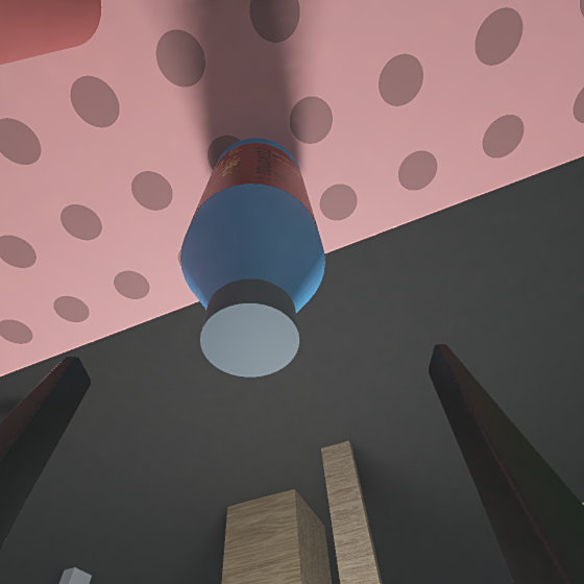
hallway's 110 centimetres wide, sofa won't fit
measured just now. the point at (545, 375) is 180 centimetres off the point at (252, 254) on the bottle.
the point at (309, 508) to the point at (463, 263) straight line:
163.3 centimetres
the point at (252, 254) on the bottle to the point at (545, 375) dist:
180 centimetres
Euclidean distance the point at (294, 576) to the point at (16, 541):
166.3 centimetres
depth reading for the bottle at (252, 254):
11.8 centimetres
